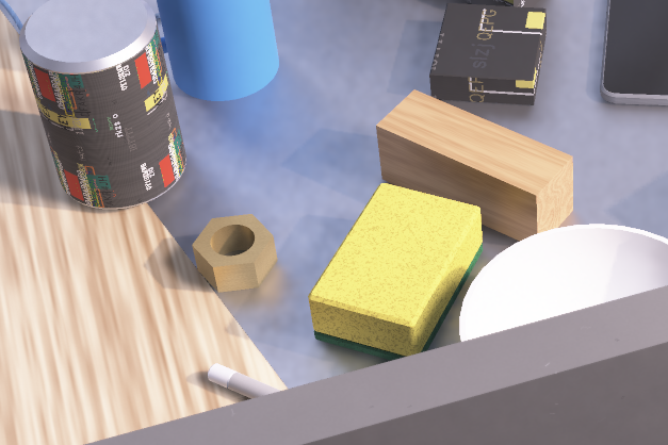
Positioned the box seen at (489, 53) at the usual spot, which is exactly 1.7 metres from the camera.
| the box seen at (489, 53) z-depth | 1.7 metres. |
